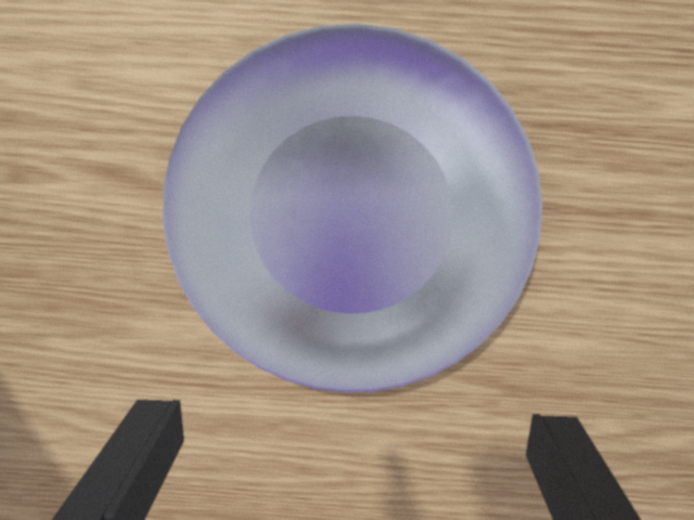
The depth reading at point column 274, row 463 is 384 mm.
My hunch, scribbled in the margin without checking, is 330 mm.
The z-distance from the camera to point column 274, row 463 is 384 mm.
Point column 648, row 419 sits 364 mm from the camera.
